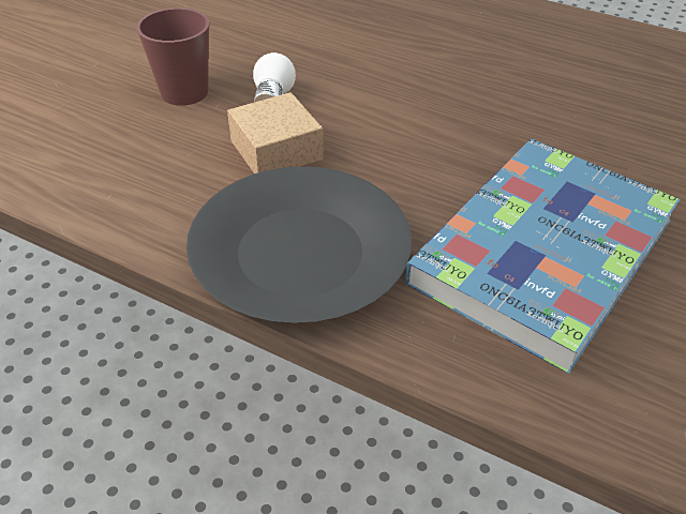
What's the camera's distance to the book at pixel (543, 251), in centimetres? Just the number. 55
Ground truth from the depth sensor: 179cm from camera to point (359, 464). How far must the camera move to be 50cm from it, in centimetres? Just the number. 129
